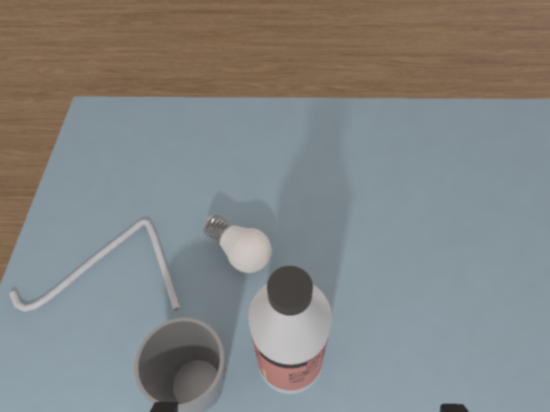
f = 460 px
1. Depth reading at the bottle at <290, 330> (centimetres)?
~31.3 centimeters
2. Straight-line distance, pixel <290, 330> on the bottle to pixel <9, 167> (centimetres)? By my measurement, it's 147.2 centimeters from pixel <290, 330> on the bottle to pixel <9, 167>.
147.2 centimeters
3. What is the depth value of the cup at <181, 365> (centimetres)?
~43.8 centimeters
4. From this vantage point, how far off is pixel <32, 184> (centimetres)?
~144.8 centimeters
